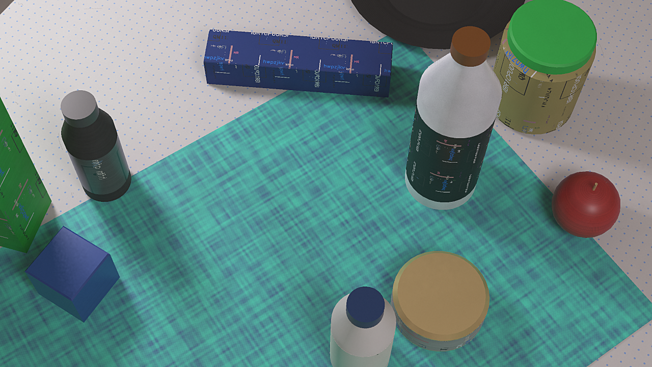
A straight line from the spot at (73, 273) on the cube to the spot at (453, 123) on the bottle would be 35 cm long.
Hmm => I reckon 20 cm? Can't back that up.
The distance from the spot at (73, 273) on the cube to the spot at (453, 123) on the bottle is 35 cm.
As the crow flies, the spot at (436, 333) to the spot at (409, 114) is 25 cm.
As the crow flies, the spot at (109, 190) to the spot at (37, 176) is 7 cm.
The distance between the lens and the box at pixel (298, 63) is 96 cm.
